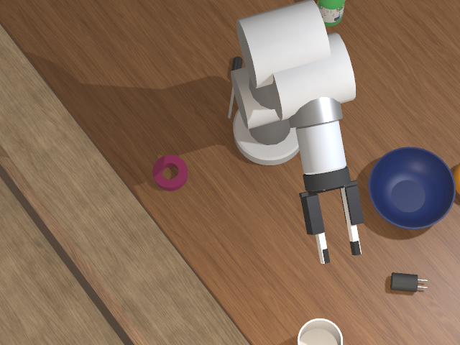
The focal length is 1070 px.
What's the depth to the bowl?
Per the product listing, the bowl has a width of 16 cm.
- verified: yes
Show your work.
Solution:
Actual size = 16.0 cm (from the question)
Edge pixels: (381, 157), (442, 218)
Apparent size = sqrt((442 - 381)^2 + (218 - 157)^2) = 86 px
Distance from the camera = focal length * actual size / apparent size = 1070 * 16.0 / 86 = 199.1 cm
